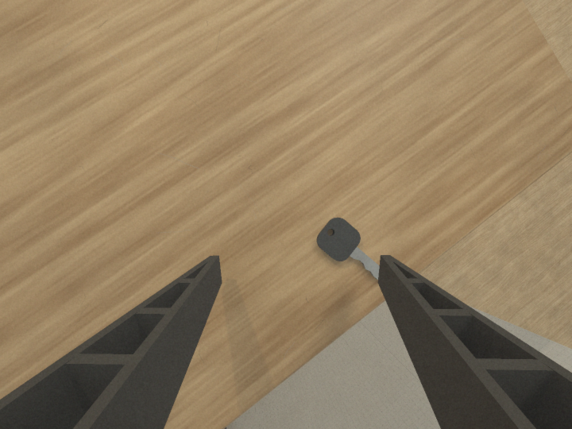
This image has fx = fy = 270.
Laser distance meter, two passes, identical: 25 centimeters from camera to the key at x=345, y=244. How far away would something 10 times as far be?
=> 250 centimeters.
